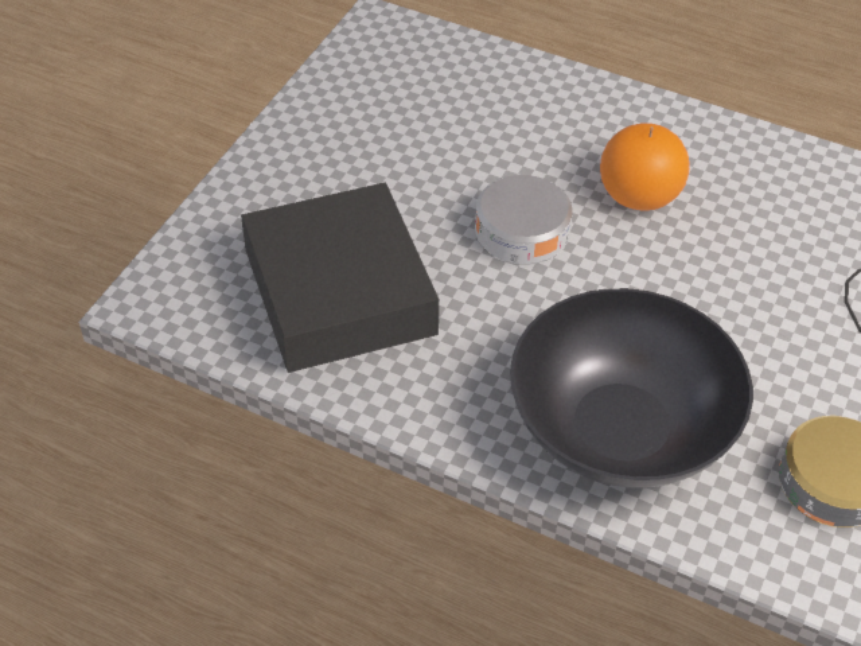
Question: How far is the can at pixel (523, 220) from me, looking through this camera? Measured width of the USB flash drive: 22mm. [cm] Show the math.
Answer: Actual size: about 8.3 cm
Edge pixels: (475, 220), (571, 220)
Size in pixels = 571 - 475 = 96 px
Focal length: about 1350 px
Depth = focal length * actual size / size in pixels = 1350 * 8.3 / 96 = 116.7 cm
